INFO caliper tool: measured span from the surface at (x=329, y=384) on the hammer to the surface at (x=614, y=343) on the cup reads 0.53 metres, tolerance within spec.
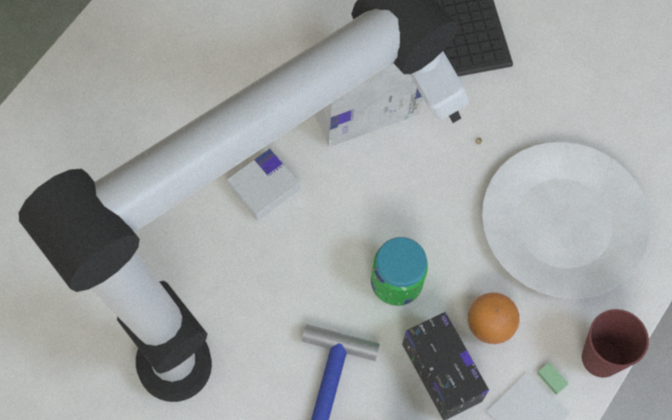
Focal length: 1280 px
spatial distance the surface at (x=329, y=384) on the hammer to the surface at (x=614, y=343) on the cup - 0.53 metres
